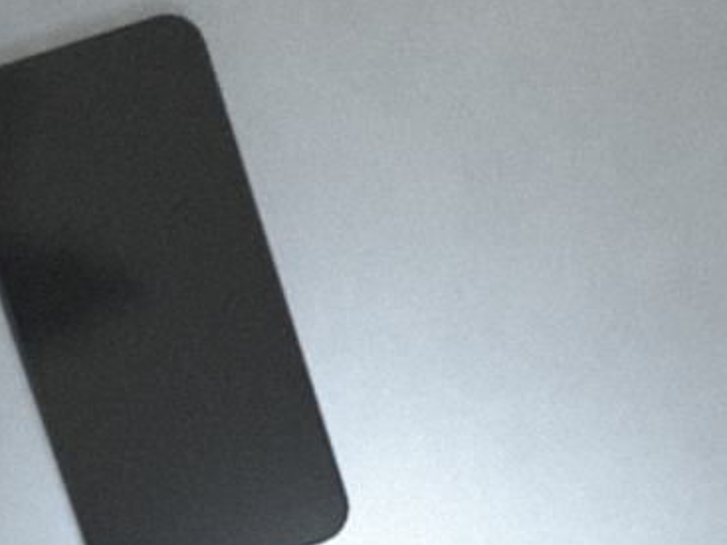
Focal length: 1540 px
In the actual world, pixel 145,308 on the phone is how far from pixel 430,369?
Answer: About 82 millimeters
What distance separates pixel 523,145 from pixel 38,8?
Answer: About 135 millimeters
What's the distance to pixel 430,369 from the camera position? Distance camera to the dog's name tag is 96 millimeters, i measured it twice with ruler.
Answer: About 424 millimeters
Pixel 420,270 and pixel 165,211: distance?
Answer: About 73 millimeters
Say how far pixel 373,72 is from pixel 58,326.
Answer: About 107 millimeters
